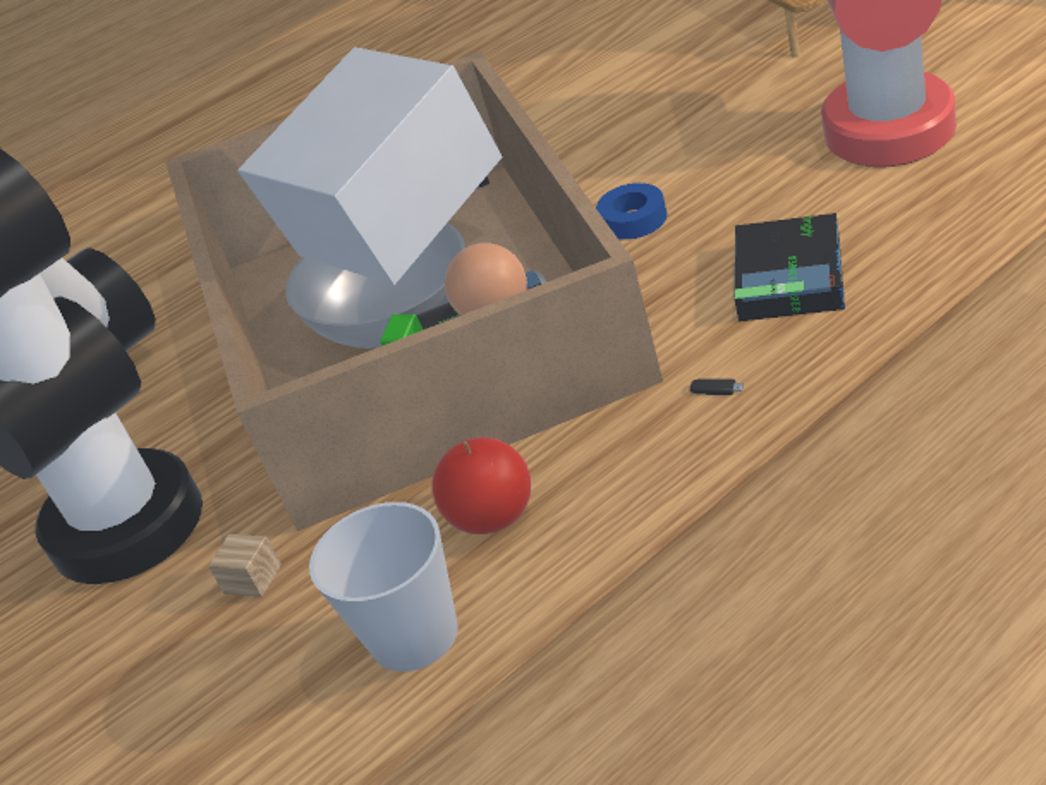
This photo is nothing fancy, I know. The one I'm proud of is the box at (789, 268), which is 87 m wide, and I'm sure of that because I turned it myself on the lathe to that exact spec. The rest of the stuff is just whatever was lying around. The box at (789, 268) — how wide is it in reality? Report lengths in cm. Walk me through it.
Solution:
87 m can't be right, so I'll go by the picture.
Distance ≈ 120.4 cm
Edges: (735, 273), (841, 261)
Apparent size = √((841 − 735)² + (273 − 261)²) = 107 px
Focal length ≈ 1470 px
Physical size = distance × apparent size ÷ focal length = 120.4 × 107 ÷ 1470 = 8.8 cm
